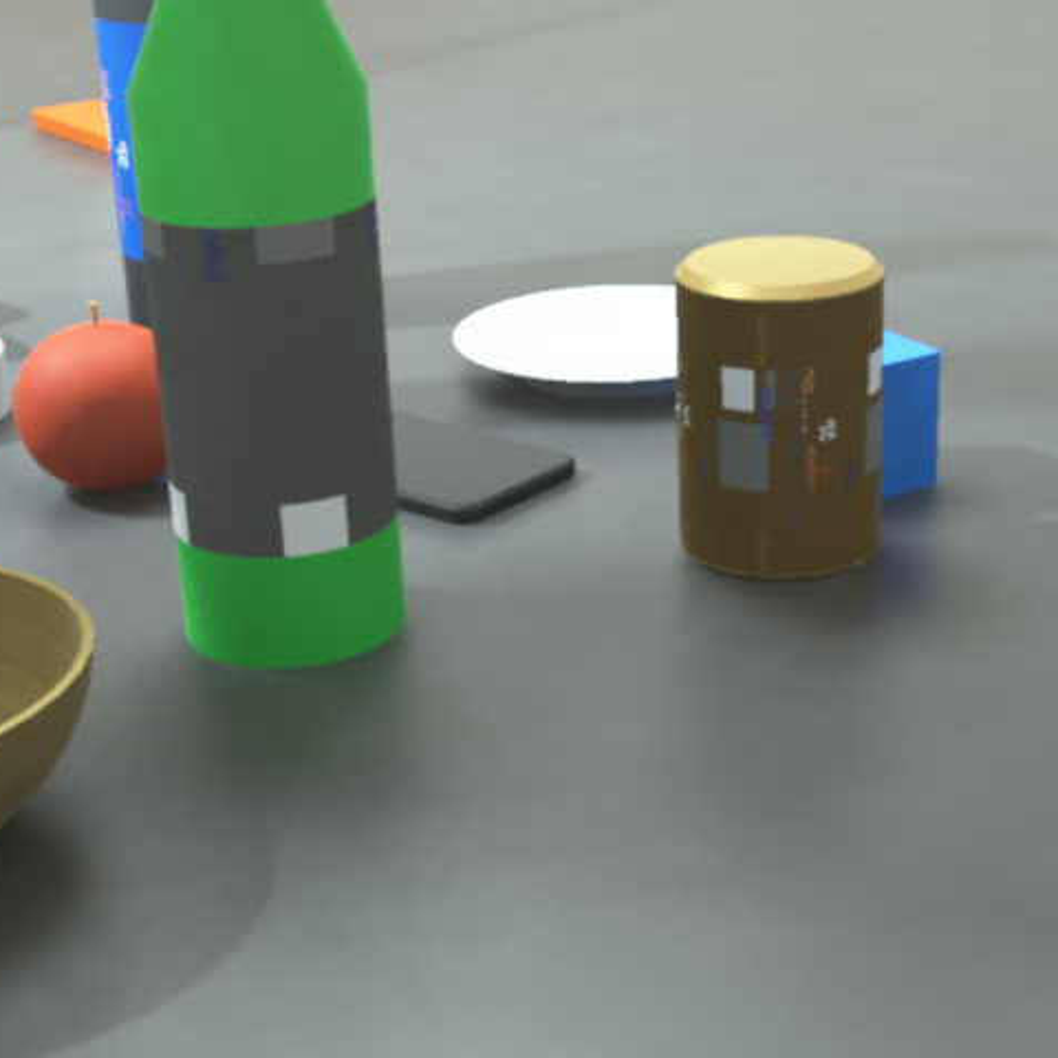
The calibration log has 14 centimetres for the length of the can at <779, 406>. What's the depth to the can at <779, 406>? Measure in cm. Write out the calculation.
Actual size = 14.0 cm (your figure)
Edges: (779, 236), (779, 583)
Apparent size = 583 - 236 = 347 px
Focal length ~ 2190 px
Distance = focal length * actual size / apparent size = 2190 * 14.0 / 347 = 88.4 cm
